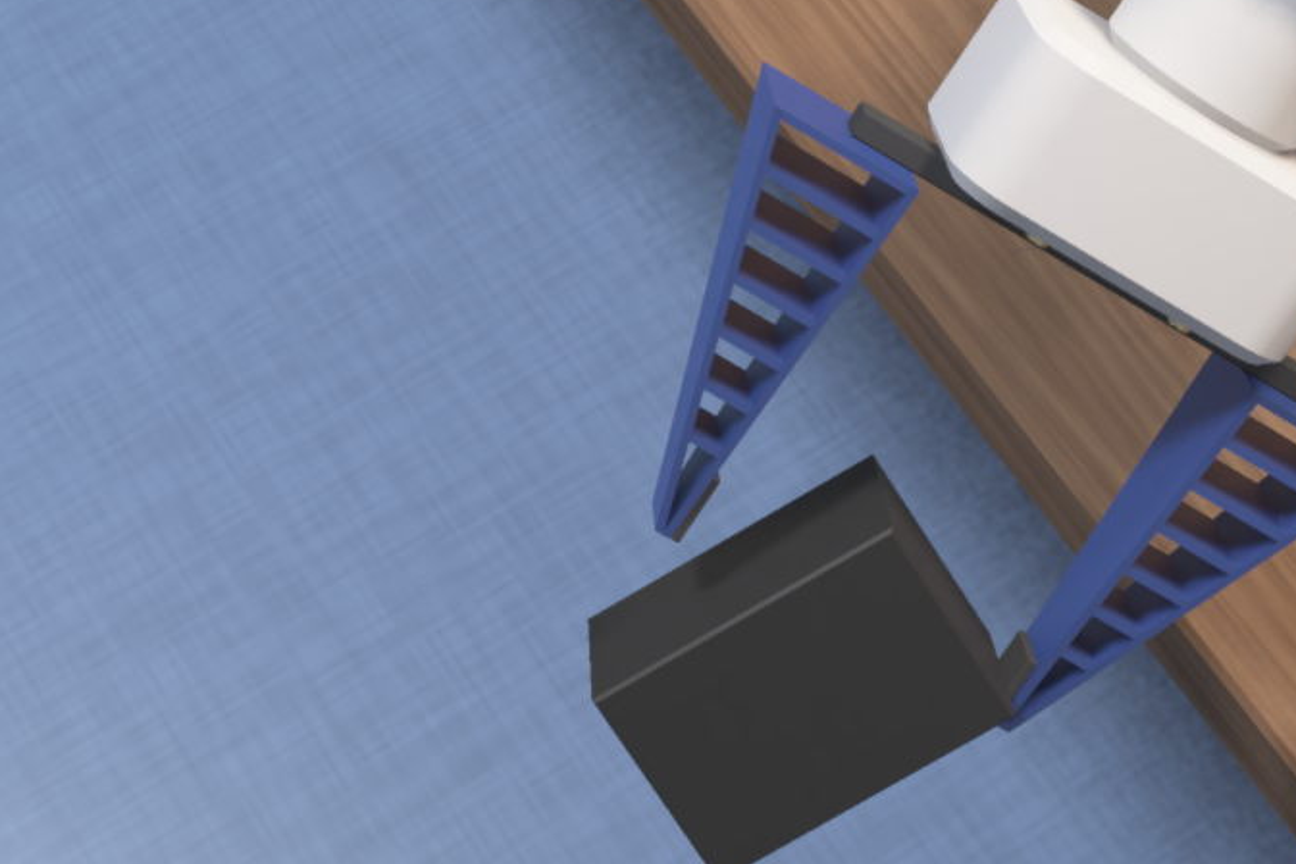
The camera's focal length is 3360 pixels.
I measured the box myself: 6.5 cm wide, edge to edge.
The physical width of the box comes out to 6.5 cm.
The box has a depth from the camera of 59.2 cm.
